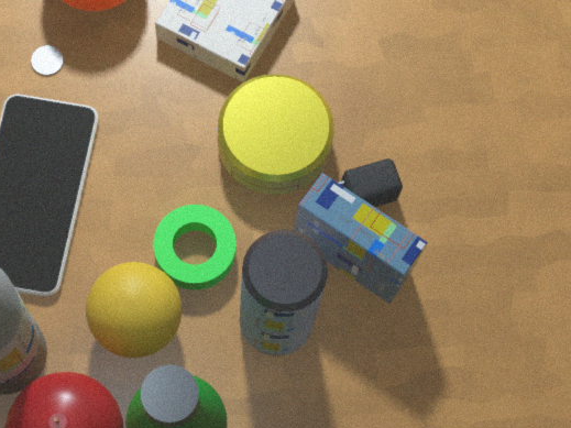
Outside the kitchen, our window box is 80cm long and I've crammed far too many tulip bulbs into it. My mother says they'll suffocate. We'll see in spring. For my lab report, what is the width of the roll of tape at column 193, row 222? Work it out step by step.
Depth ~ 87.0 cm
Endpoints: (154, 247), (234, 247)
Apparent span = 234 - 154 = 80 px
Focal length ~ 1210 px
Physical span = depth * apparent span / focal length = 87.0 * 80 / 1210 = 5.8 cm
